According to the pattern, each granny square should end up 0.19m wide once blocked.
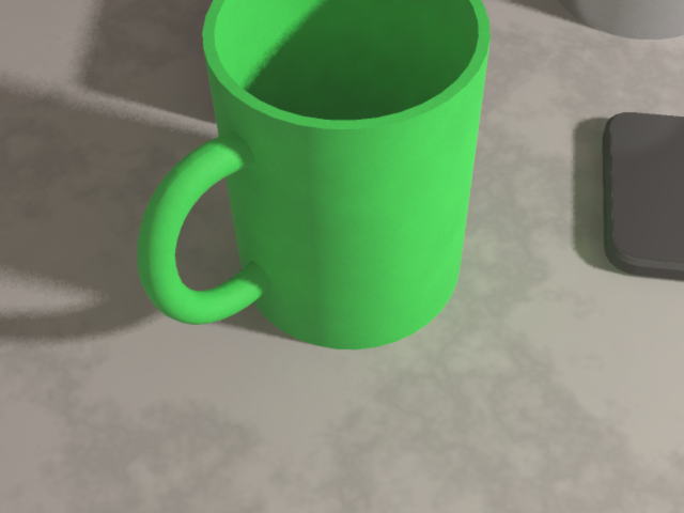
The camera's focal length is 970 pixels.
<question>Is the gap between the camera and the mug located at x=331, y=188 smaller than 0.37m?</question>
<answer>yep</answer>
